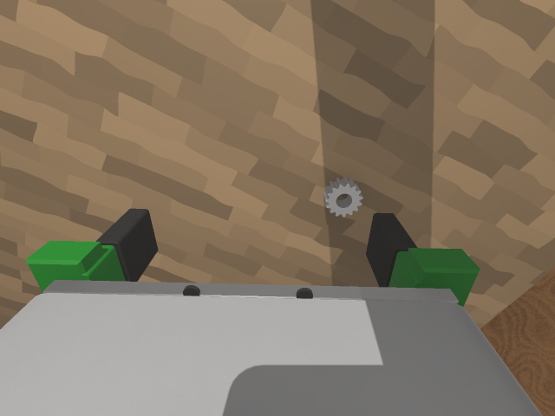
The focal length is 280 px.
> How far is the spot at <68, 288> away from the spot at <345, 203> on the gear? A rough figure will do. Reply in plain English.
That's roughly 7 inches.
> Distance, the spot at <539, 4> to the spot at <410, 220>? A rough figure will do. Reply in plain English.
Approximately 6 inches.
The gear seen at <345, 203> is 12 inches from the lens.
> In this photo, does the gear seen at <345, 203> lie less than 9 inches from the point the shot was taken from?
no
